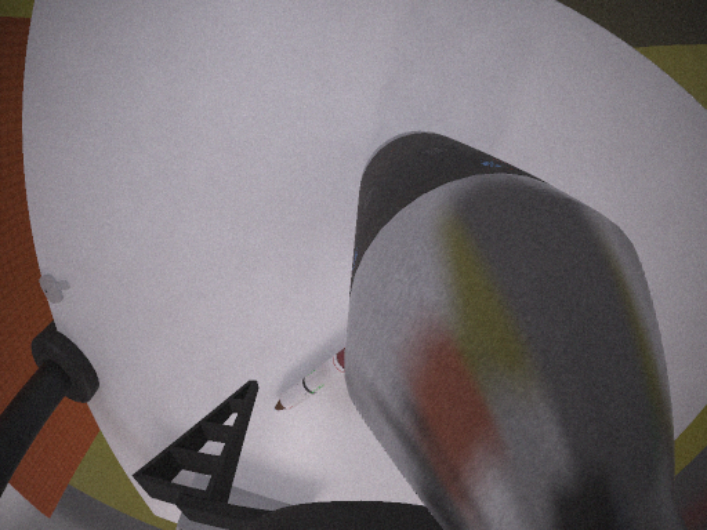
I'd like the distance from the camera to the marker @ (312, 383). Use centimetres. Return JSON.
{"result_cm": 22.4}

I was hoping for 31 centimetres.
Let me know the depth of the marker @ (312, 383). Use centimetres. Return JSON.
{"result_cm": 22.4}

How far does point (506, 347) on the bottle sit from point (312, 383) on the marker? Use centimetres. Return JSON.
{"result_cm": 20.8}

